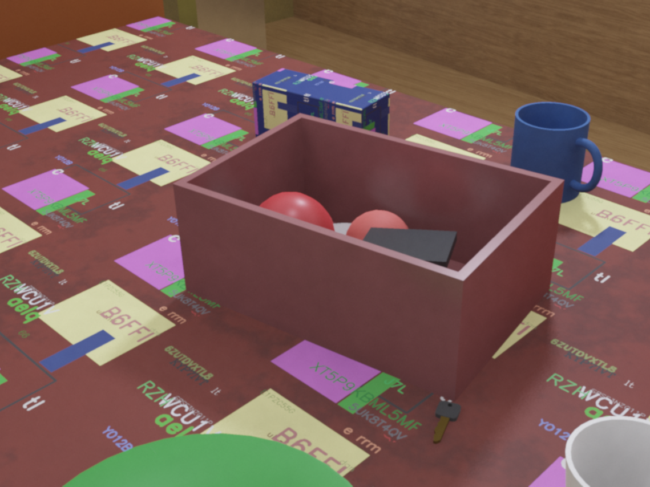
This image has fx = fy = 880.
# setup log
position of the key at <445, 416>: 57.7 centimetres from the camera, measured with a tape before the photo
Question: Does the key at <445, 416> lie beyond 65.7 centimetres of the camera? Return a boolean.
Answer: false

